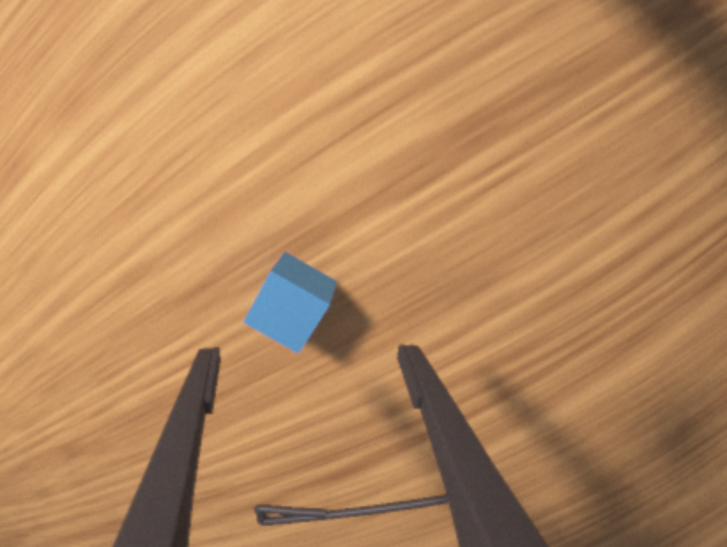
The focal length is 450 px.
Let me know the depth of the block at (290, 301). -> 7.6 inches
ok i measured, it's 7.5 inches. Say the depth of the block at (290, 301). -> 7.5 inches
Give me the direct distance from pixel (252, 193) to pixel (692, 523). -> 16.7 inches
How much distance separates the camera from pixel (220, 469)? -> 10.5 inches
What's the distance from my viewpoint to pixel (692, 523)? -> 10.8 inches
